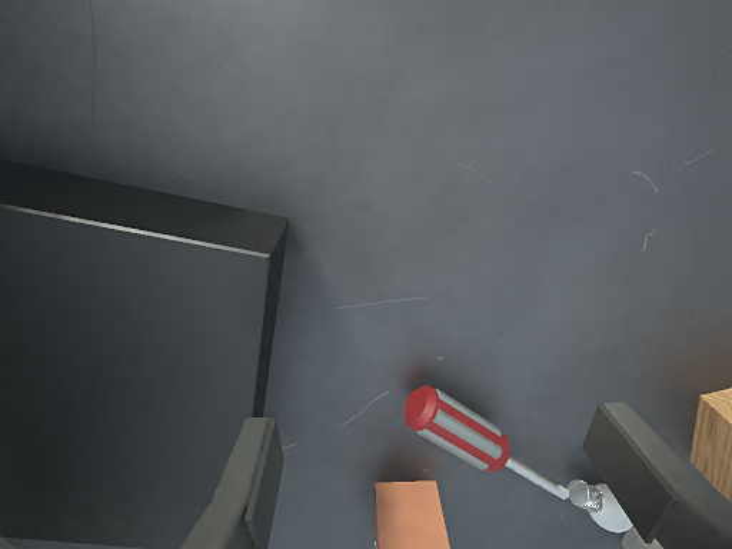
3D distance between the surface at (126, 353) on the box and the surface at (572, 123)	0.17 metres.
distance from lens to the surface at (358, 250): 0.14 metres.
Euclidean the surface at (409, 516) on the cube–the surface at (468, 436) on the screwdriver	0.07 metres.
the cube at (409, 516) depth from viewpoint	0.19 metres.
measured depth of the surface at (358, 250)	0.14 metres.
